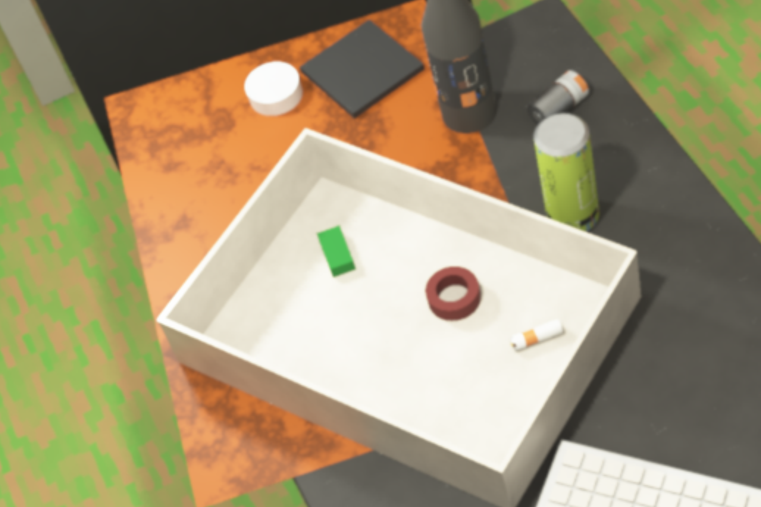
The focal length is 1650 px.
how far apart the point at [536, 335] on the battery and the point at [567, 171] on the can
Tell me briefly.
Straight line: 0.16 meters.

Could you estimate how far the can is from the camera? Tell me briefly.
The camera is 1.58 meters from the can.

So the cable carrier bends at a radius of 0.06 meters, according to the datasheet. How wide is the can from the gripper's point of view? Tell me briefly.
The can: about 0.05 meters.

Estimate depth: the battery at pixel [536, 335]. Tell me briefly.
Somewhere near 1.58 meters.

